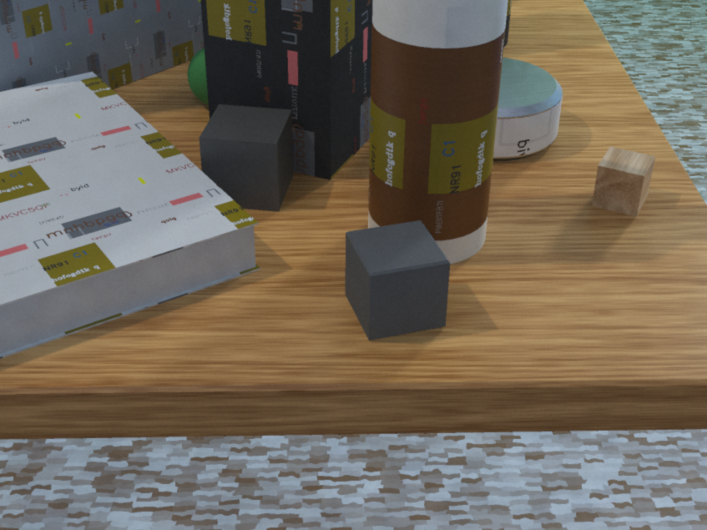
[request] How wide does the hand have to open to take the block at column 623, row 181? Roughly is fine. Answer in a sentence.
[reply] For the block at column 623, row 181, the width is 1 in.
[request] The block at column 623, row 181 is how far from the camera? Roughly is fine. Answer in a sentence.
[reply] Measured from the camera, the block at column 623, row 181 is 22 in away.
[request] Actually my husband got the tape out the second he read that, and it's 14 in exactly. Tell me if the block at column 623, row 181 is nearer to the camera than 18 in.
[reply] yes
